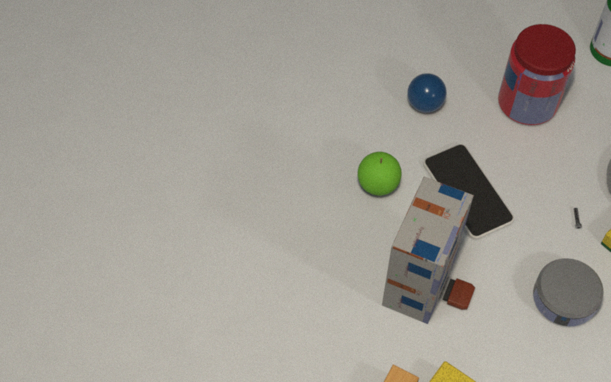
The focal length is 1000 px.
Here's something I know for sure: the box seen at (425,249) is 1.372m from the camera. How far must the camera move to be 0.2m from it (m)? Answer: 1.172m
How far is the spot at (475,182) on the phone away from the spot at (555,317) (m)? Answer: 0.266m
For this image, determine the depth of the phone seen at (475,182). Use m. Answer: 1.647m
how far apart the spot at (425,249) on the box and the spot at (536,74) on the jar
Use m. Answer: 0.409m
